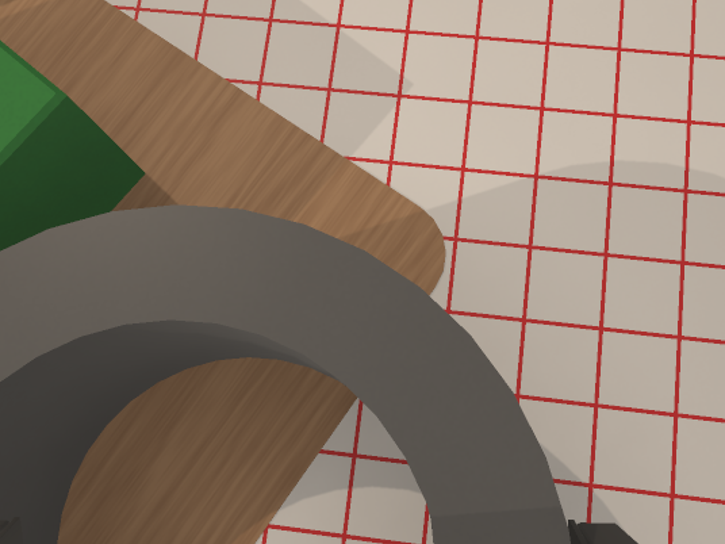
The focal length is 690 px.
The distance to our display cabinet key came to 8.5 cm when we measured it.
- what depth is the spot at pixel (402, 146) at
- Approximately 15.4 cm
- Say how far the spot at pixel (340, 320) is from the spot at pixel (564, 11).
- Approximately 10.3 cm
